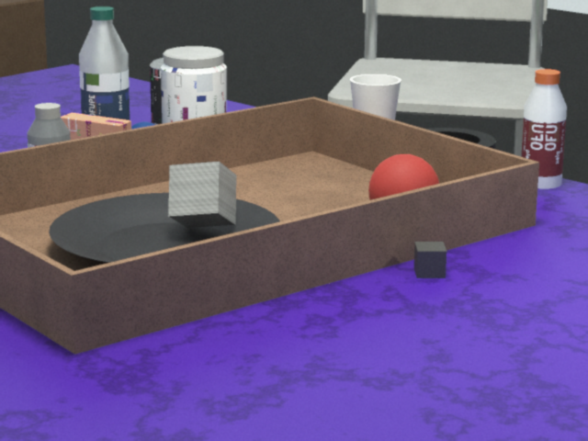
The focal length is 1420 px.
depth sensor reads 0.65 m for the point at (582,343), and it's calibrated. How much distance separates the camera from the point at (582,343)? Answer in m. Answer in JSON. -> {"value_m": 0.65}
